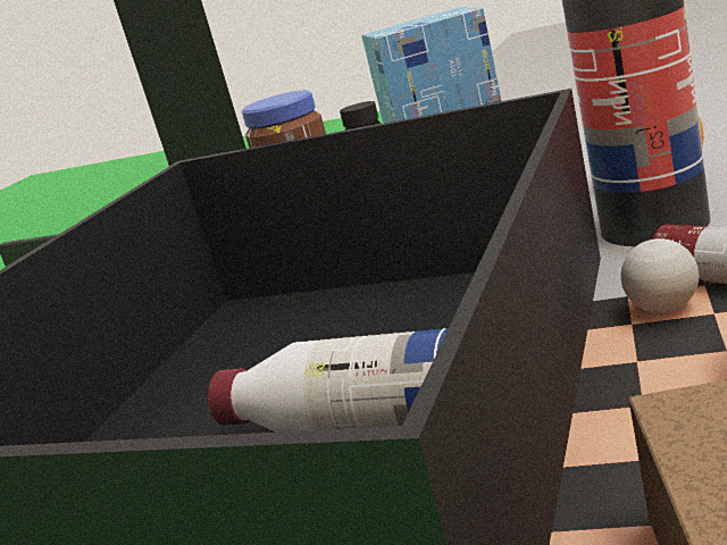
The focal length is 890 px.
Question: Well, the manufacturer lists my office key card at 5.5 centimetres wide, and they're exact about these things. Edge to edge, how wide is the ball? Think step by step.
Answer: Distance ~ 50.4 cm
Opposite edges: (620, 276), (698, 276)
Size in the image = 698 - 620 = 78 px
Actual size = distance * size in the image / focal length = 50.4 * 78 / 890 = 4.4 cm
